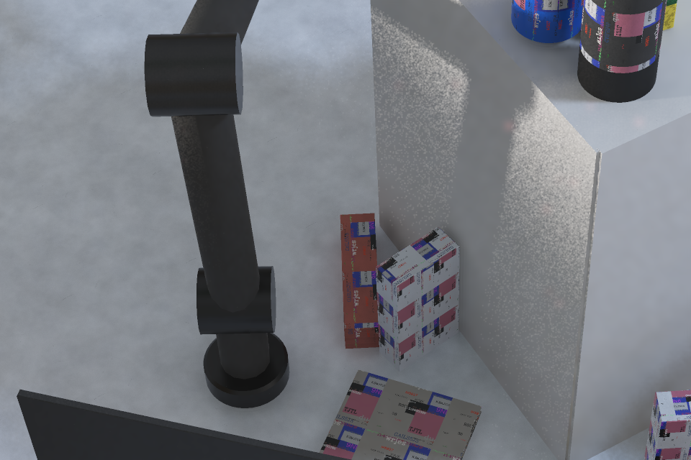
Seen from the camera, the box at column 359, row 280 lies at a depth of 2.2m.
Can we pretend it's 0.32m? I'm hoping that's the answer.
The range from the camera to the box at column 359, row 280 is 2.2m.
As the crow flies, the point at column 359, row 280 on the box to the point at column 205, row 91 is 0.6m.
